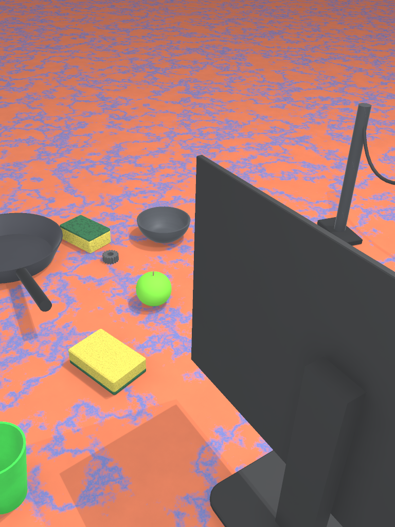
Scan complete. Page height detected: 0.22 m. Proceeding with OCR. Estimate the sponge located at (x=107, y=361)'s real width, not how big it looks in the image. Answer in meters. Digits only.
0.078
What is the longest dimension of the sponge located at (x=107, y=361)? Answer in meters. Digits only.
0.116
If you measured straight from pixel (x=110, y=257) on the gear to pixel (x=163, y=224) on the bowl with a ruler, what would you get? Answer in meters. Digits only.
0.187
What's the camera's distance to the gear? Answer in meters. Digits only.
1.14
